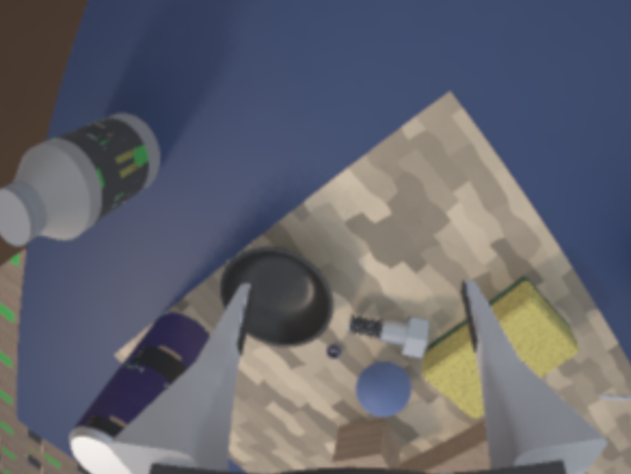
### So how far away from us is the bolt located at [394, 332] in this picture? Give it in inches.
12

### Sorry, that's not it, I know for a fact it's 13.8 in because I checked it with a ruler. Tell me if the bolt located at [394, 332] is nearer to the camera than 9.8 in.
no

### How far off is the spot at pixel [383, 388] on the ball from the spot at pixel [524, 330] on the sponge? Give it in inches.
4.5

